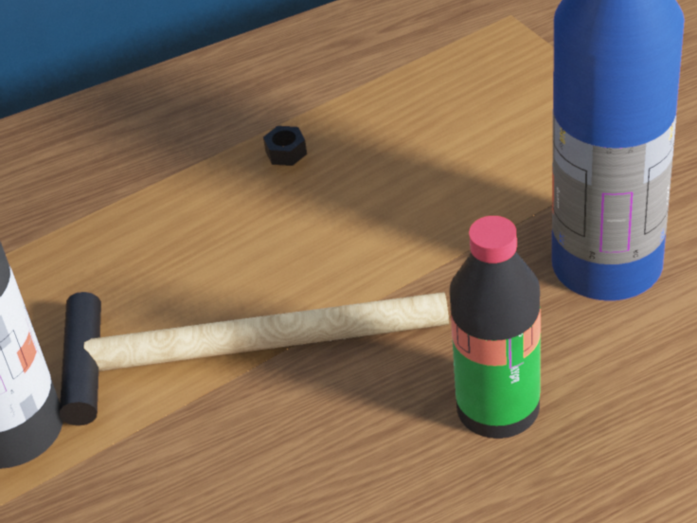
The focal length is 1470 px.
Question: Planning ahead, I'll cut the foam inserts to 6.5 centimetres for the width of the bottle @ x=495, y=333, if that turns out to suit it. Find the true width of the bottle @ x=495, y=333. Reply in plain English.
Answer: I'd estimate 5.8 centimetres.

